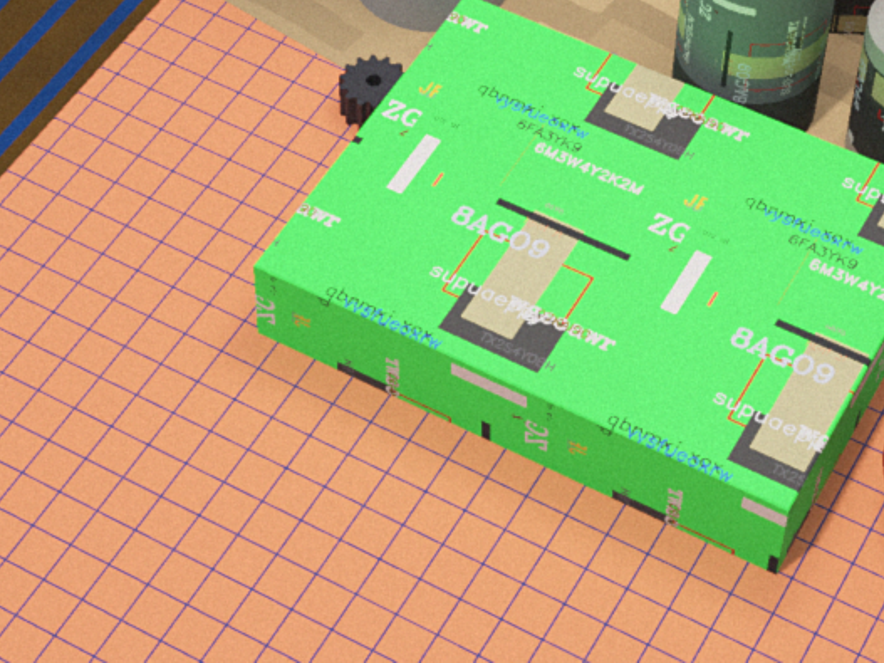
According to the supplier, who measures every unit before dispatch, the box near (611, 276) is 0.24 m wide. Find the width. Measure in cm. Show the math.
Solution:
Real span ≈ 24.0 cm (your figure)
So the width is 24.0 cm.
